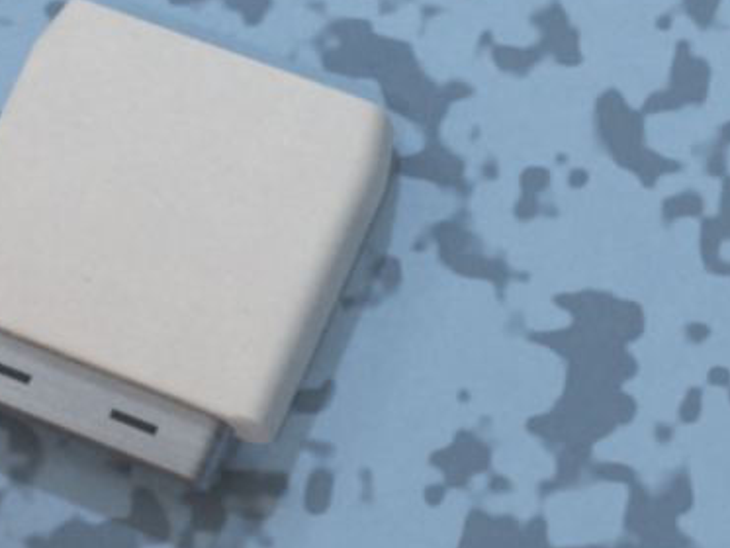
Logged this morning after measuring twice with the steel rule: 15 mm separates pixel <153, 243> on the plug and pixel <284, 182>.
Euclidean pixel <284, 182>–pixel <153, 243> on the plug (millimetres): 15
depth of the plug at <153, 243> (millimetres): 321
